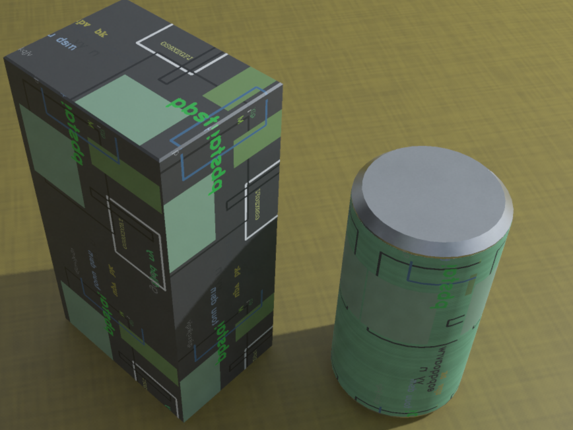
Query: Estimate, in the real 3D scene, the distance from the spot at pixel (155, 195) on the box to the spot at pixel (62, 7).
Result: approx. 16.9 in
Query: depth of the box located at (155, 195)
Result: approx. 11.6 in
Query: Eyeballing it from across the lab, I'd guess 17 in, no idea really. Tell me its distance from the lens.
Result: approx. 11.6 in
